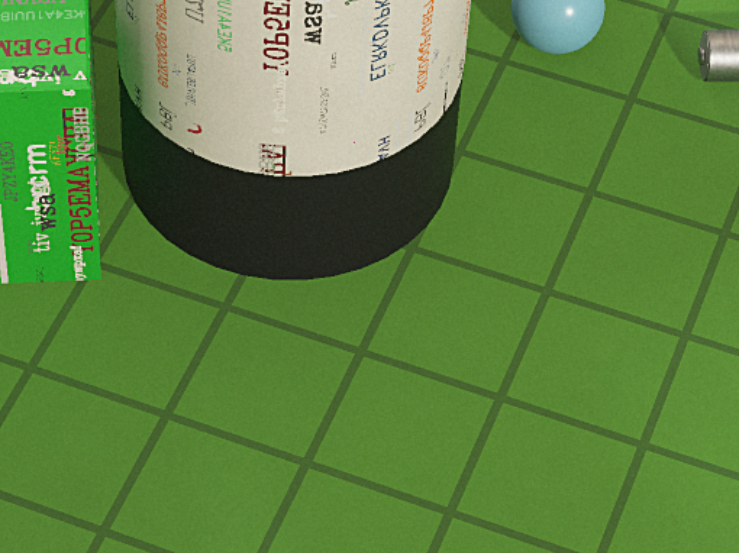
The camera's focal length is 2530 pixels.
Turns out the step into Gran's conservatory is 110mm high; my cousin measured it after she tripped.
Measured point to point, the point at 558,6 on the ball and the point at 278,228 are 109mm apart.
